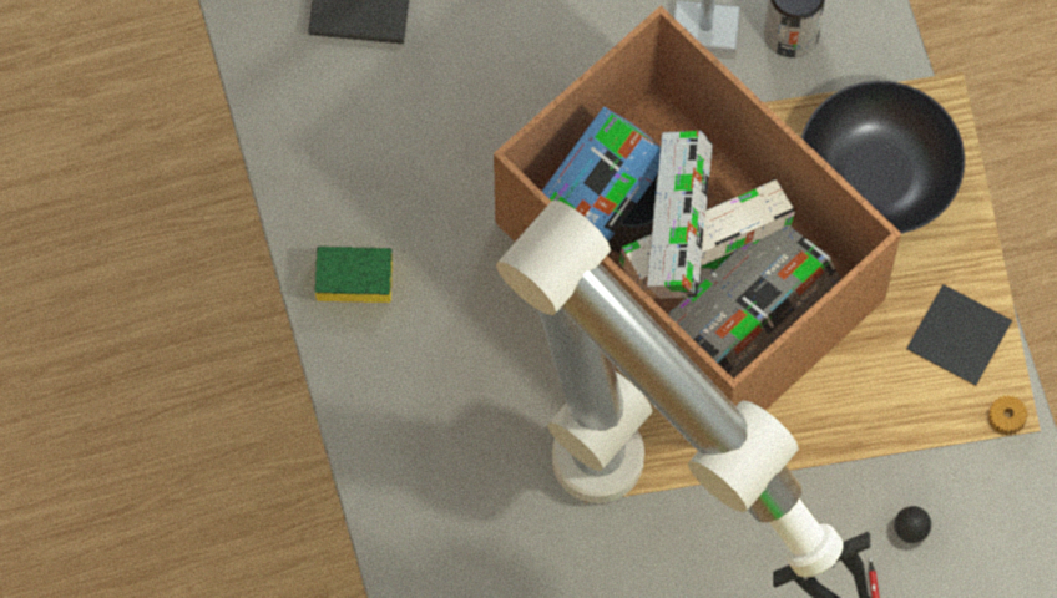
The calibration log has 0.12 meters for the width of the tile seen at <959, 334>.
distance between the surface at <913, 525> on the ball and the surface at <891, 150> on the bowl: 0.62 meters.
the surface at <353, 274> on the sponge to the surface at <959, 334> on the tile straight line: 0.93 meters.
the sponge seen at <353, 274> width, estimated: 0.12 meters.
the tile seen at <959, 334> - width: 0.12 meters.
